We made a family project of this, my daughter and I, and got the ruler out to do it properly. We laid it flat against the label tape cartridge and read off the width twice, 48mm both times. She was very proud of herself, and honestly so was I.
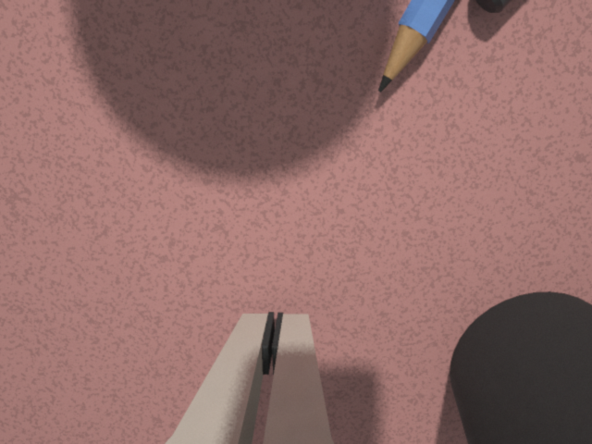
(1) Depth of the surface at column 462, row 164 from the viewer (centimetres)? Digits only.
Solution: 10.2
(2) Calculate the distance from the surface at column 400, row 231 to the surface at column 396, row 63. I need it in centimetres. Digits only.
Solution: 4.3
